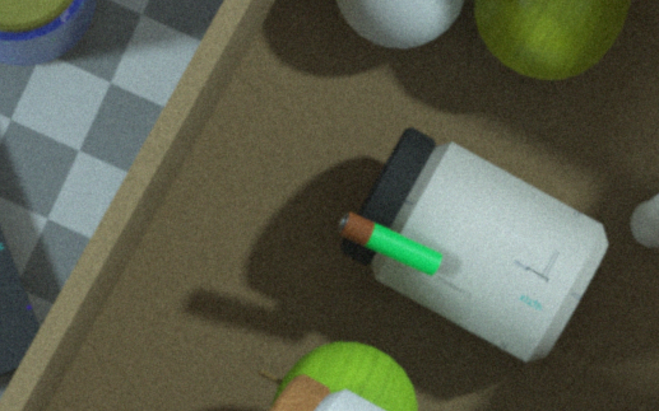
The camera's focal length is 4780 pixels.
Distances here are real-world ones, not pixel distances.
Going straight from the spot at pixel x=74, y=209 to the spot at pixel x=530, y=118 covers 20 centimeters.
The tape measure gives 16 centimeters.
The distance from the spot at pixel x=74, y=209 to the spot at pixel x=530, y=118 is 16 centimeters.
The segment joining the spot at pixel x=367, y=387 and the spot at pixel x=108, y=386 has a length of 12 centimeters.
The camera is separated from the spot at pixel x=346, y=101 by 165 centimeters.
